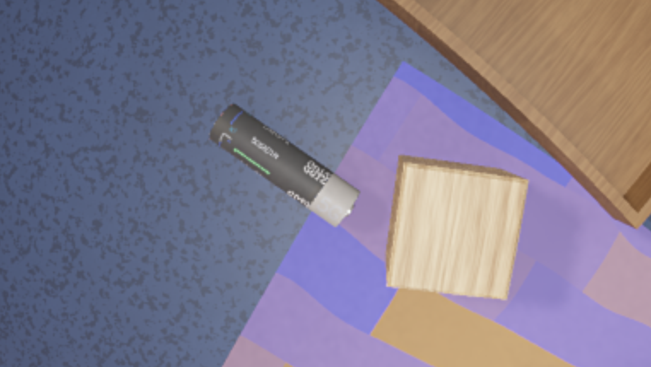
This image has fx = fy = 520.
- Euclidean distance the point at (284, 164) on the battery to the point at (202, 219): 0.05 meters
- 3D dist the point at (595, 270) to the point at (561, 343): 0.04 meters
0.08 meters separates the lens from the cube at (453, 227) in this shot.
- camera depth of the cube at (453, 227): 0.08 meters
